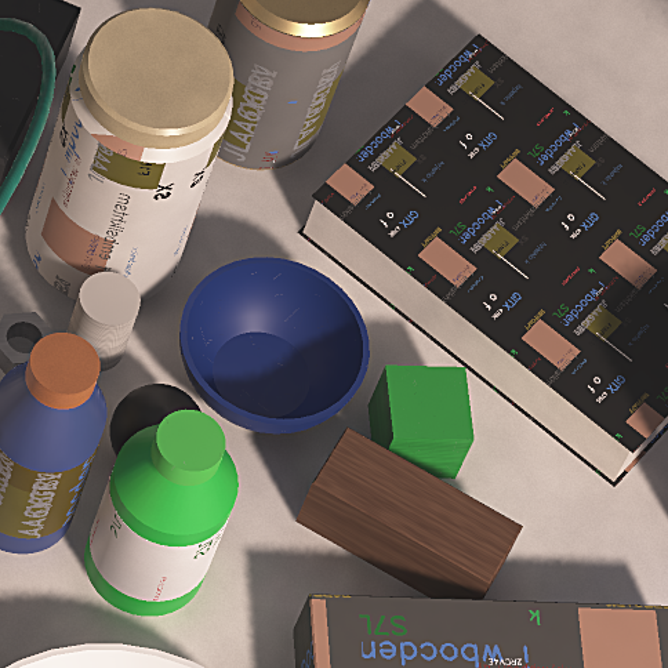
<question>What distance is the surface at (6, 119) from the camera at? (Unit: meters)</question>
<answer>2.13 metres</answer>
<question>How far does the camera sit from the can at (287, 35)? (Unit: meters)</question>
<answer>2.1 metres</answer>
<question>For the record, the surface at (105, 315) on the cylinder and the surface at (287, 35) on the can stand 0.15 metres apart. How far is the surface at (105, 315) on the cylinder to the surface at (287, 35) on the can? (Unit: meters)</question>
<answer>0.15 metres</answer>
